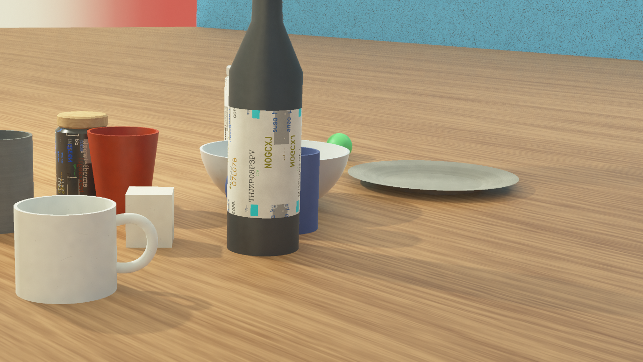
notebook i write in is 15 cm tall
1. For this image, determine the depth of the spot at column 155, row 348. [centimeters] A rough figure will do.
78 cm
